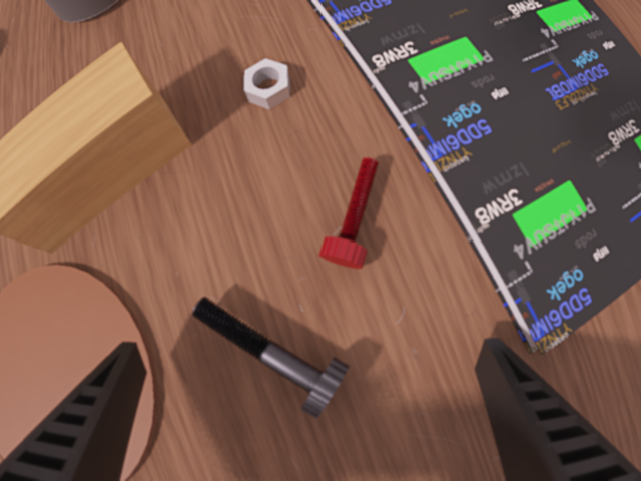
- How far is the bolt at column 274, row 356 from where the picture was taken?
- 0.125 m.
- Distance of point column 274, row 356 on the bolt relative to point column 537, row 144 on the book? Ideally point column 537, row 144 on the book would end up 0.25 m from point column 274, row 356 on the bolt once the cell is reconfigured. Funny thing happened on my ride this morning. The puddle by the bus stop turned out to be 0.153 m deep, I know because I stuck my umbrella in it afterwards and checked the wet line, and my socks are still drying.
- 0.114 m.
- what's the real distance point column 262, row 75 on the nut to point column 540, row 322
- 0.134 m.
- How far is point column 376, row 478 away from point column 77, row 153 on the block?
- 0.142 m.
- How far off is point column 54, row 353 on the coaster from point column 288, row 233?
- 0.101 m.
